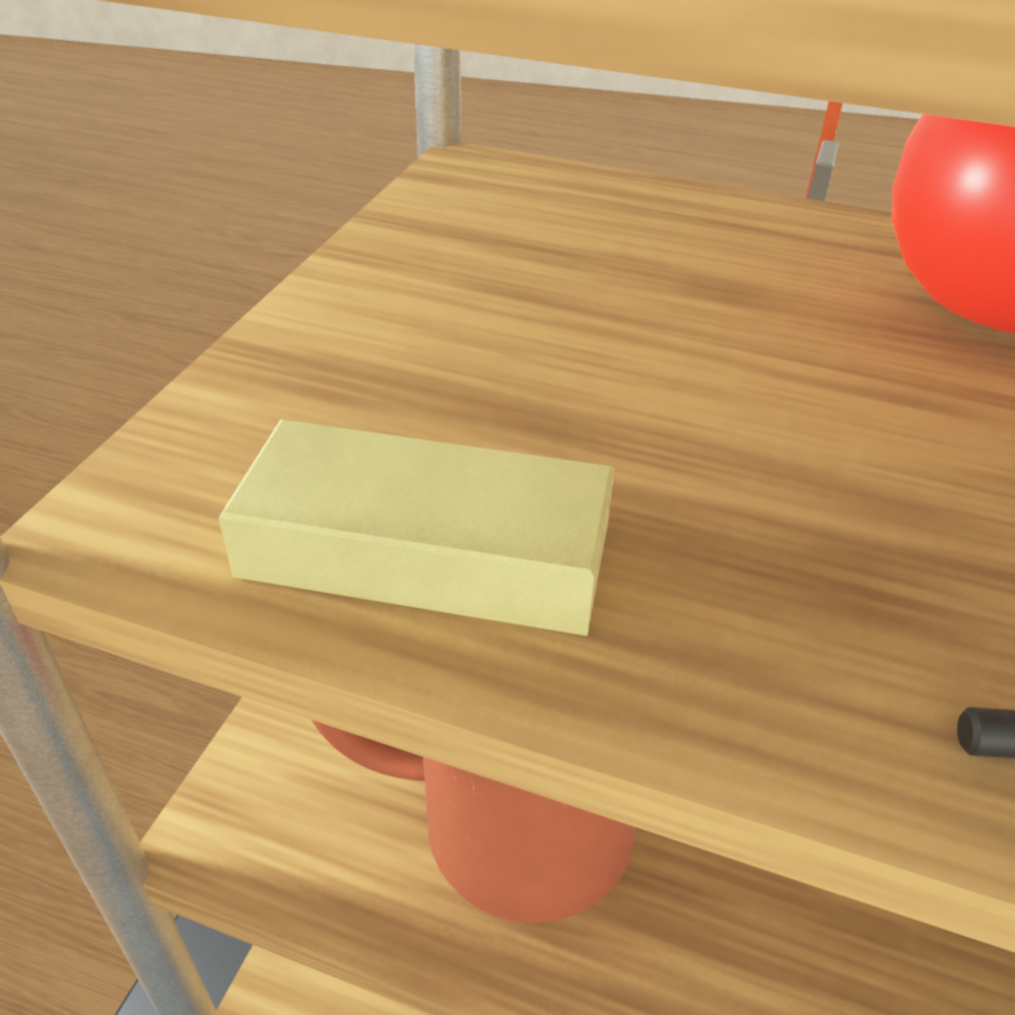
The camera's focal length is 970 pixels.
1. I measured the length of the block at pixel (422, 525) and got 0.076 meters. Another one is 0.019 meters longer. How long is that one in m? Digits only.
0.095
